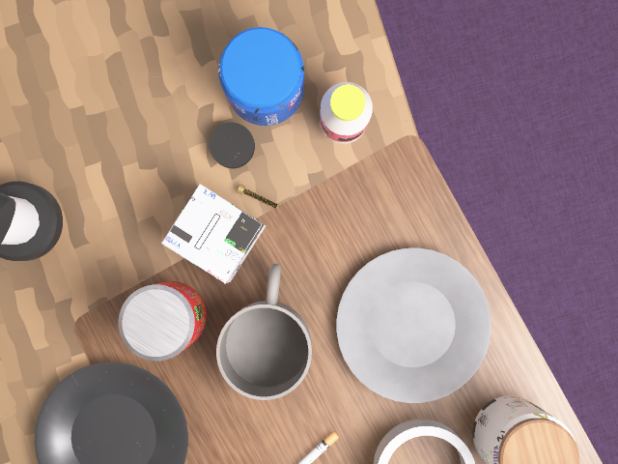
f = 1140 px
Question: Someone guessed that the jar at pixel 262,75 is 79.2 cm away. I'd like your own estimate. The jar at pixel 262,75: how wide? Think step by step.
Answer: Depth ~ 99.0 cm
Endpoints: (218, 76), (303, 76)
Size in the image = 303 - 218 = 85 px
True size = depth * size in the image / focal length = 99.0 * 85 / 1140 = 7.4 cm
